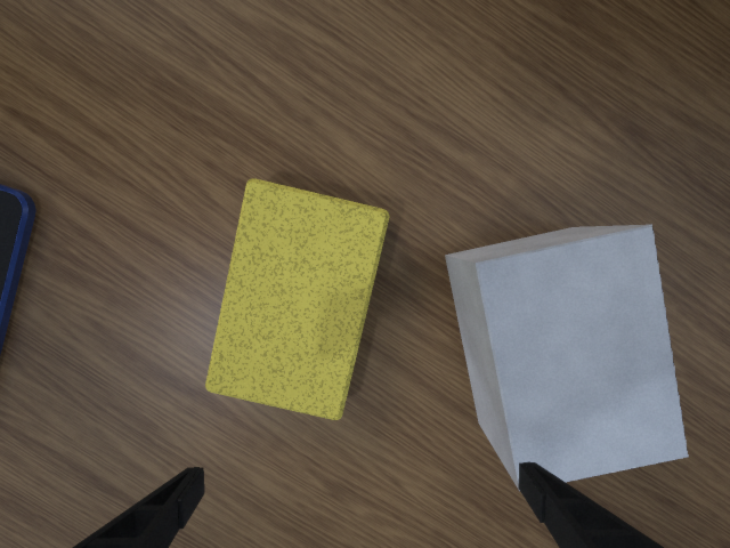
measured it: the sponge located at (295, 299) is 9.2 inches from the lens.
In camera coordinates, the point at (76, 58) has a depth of 9.9 inches.
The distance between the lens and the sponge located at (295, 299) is 9.2 inches.
